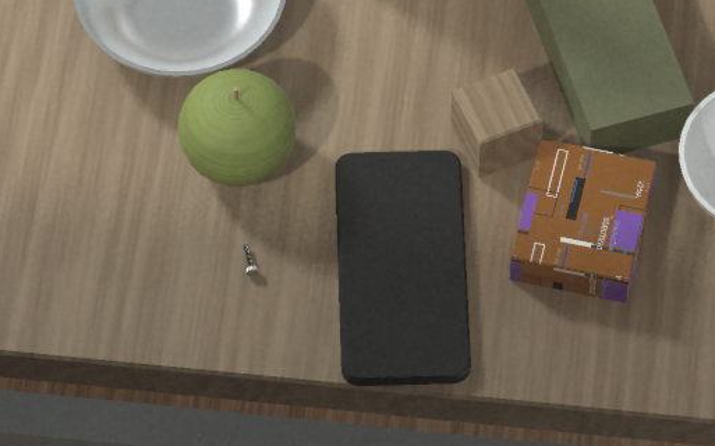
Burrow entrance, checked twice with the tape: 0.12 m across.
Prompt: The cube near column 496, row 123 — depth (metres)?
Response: Roughly 2.74 m.

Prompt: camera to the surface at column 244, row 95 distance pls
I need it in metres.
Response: Roughly 2.72 m.

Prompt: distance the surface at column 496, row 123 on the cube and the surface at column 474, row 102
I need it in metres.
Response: Roughly 0.02 m.

